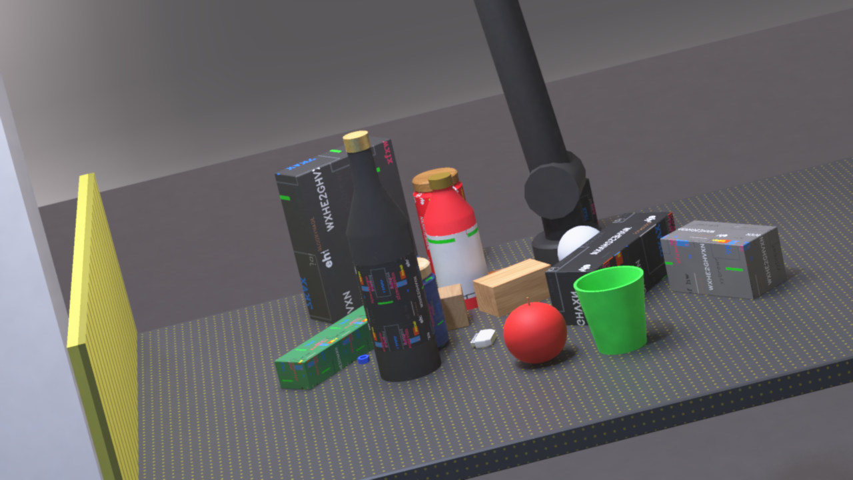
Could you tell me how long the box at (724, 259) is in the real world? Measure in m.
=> 0.15 metres
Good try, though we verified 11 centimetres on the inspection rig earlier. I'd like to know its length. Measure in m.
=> 0.11 metres
